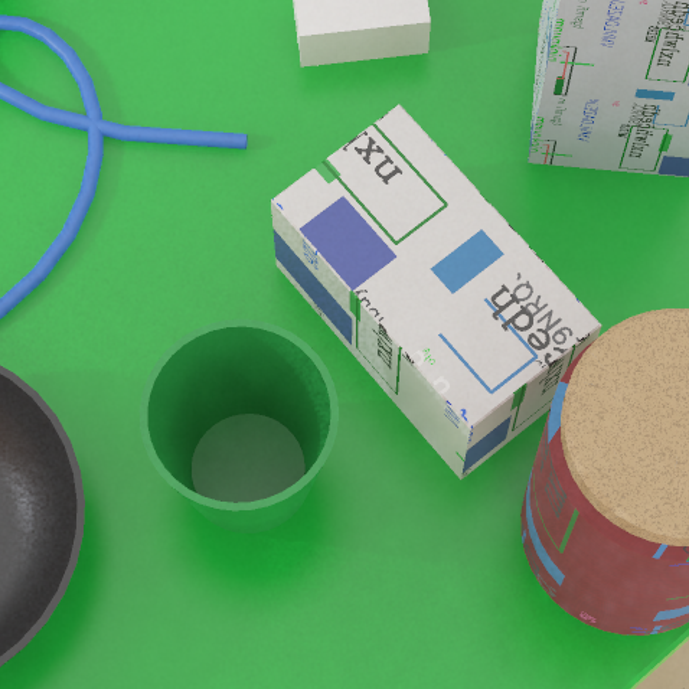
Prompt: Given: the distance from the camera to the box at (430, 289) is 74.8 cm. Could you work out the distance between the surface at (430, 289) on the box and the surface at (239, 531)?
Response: 11.7 cm

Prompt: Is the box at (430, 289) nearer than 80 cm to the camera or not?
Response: yes

